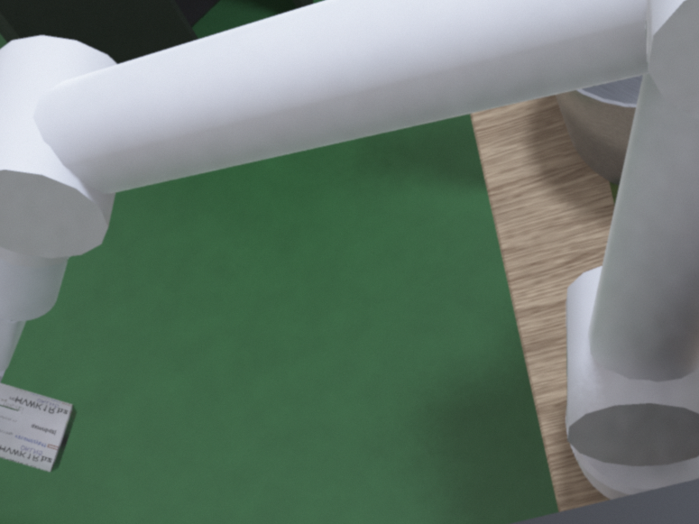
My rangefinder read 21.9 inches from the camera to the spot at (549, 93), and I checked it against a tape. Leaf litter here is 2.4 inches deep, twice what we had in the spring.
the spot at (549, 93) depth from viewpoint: 21.9 inches
